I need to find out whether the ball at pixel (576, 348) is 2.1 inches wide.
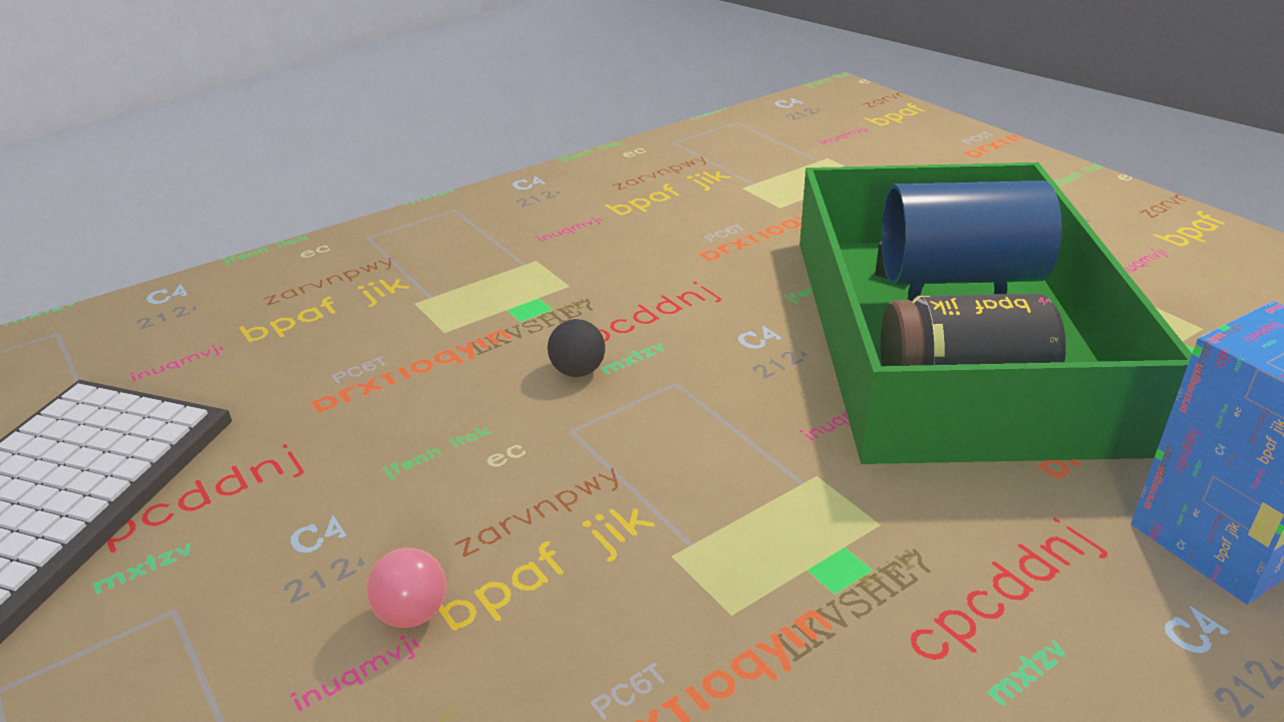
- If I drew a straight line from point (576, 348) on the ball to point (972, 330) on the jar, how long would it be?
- 10.7 inches
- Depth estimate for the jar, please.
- 25.9 inches
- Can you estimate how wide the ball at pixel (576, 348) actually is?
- 1.6 inches
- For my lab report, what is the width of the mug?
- 2.9 inches
